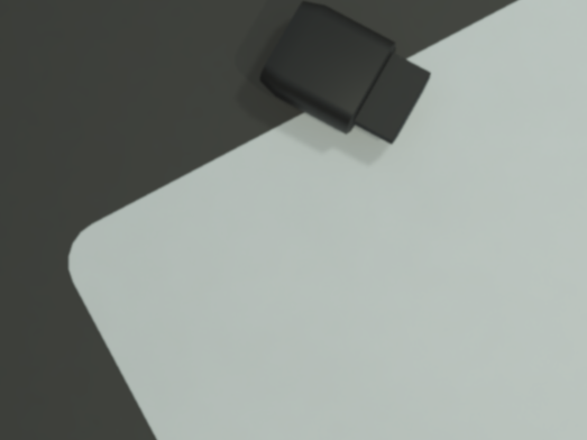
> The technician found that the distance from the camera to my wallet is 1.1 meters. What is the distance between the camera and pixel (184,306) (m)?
I'd estimate 0.751 meters.
